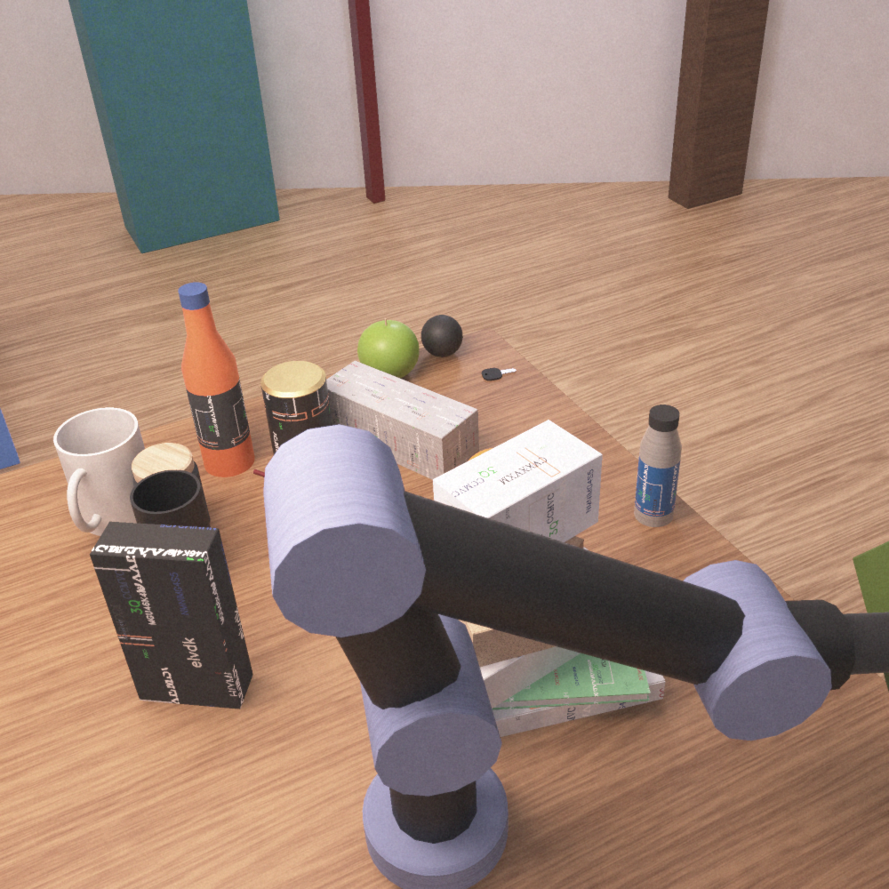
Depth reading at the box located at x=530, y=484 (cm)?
78.5 centimeters

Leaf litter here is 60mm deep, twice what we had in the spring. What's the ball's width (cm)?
5.5 centimeters

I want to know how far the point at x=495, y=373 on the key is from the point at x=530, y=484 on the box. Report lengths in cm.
56 centimeters

